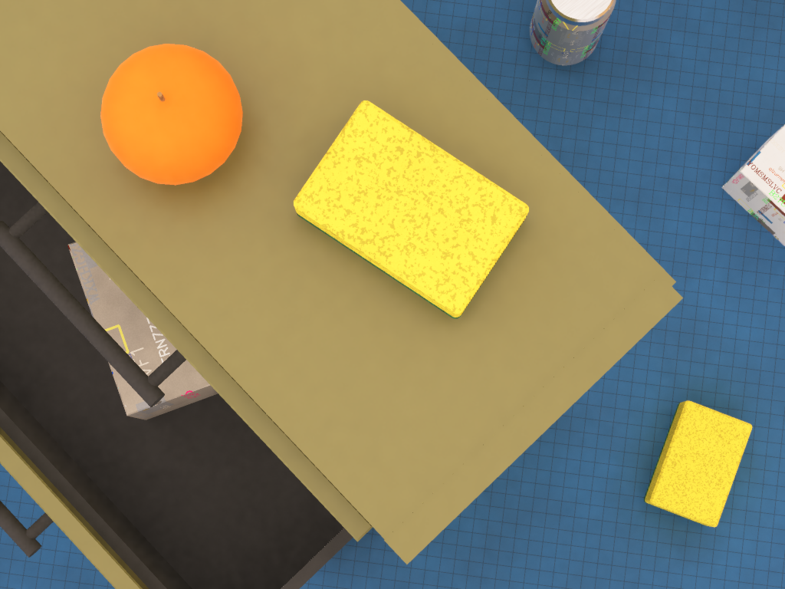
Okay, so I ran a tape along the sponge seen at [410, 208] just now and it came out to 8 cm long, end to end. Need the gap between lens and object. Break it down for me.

True span ≈ 8.0 cm, as given
Edges: (326, 153), (494, 264)
Span in the image = √((494 − 326)² + (264 − 153)²) = 201 px
Focal length ≈ 1570 px
Distance from the camera = focal length × true span ÷ span in the image = 1570 × 8.0 ÷ 201 = 62.5 cm
